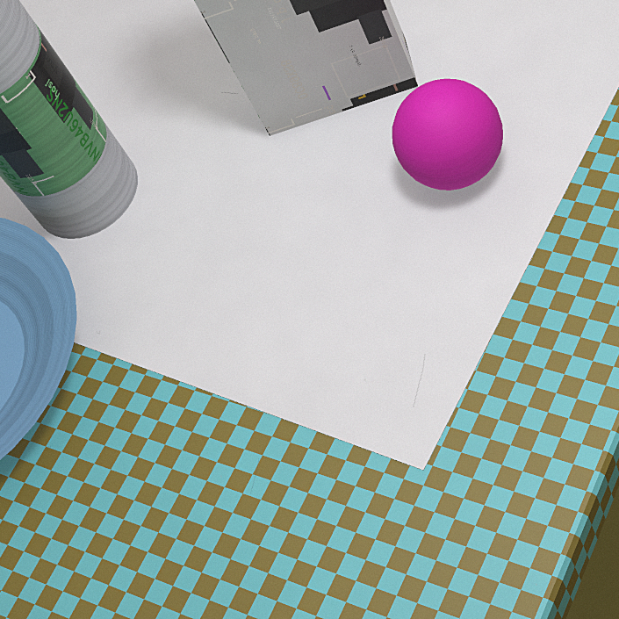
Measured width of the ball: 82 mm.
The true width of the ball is 82 mm.
